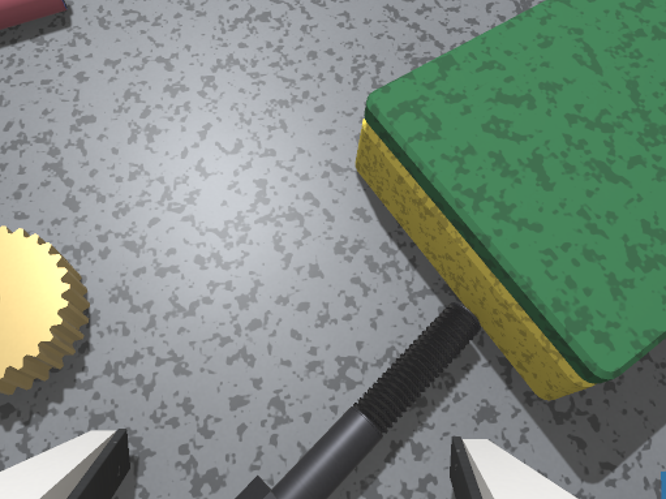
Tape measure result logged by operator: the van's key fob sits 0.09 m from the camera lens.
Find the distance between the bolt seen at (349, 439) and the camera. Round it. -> Approximately 0.09 m.
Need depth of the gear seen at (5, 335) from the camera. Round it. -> Approximately 0.1 m.
